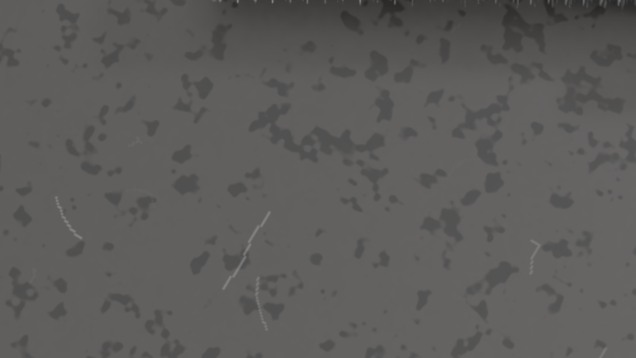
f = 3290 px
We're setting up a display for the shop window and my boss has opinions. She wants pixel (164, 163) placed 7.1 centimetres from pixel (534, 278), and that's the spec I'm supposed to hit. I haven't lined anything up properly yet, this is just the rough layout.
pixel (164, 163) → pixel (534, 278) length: 7.2 centimetres.
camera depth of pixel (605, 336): 60.6 centimetres.
